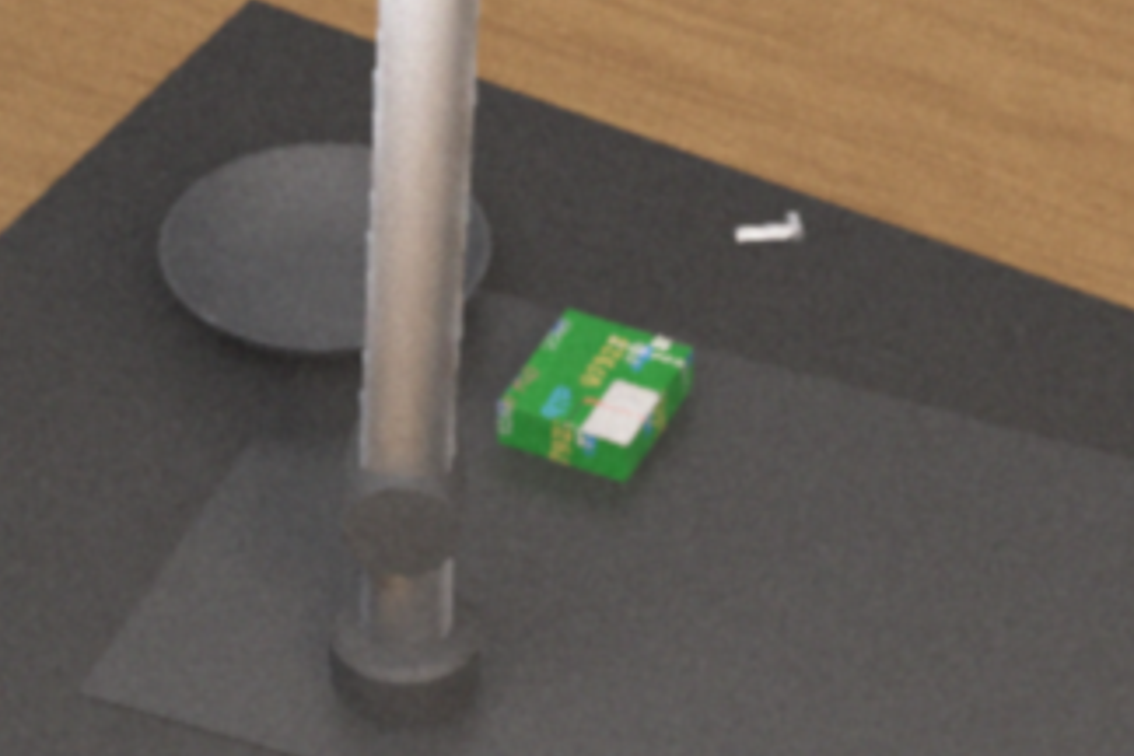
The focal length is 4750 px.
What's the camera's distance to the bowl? 2.51 m
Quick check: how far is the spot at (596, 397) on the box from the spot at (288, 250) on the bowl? 0.22 m
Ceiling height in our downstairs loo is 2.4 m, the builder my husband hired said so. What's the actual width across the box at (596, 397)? 0.08 m
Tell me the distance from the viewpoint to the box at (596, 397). 2.4 m
